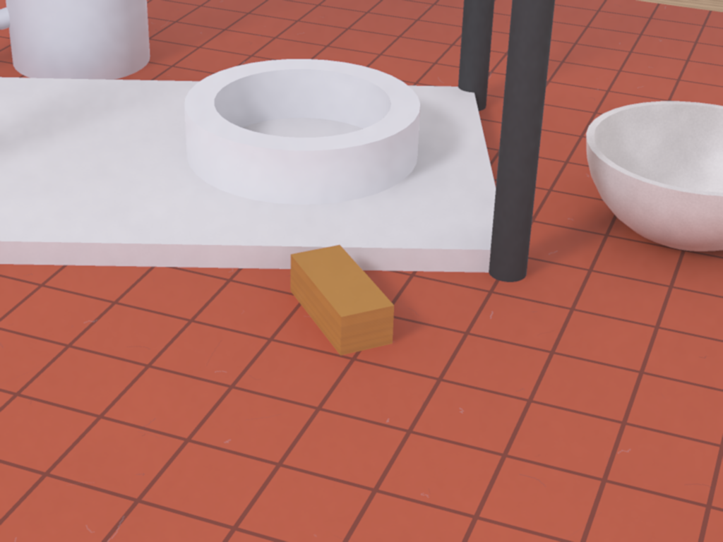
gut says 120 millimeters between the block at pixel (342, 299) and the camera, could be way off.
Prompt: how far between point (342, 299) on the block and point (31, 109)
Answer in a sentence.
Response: In the real scene, point (342, 299) on the block and point (31, 109) are separated by 228 millimeters, point to point.

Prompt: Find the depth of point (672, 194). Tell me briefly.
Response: Measured from the camera, point (672, 194) is 481 millimeters away.

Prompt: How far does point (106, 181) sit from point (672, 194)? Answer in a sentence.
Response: A straight line from point (672, 194) to point (106, 181) would be 229 millimeters long.

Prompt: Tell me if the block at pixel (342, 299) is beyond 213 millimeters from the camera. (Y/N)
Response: Y.

